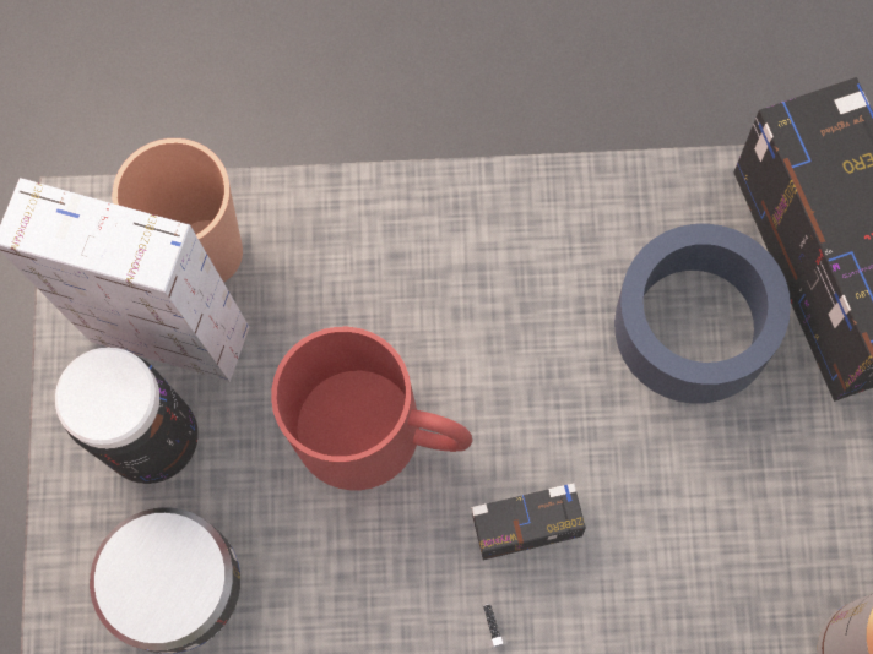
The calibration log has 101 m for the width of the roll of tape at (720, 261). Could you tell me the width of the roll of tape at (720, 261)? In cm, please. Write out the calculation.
101 m can't be right, so I'll go by the picture.
Distance from the camera: about 83.2 cm
Opposite edges: (625, 276), (775, 350)
Span in the image = sqrt((775 - 625)^2 + (350 - 276)^2) = 167 px
Focal length: about 1370 px
Actual span = distance from the camera * span in the image / focal length = 83.2 * 167 / 1370 = 10.1 cm
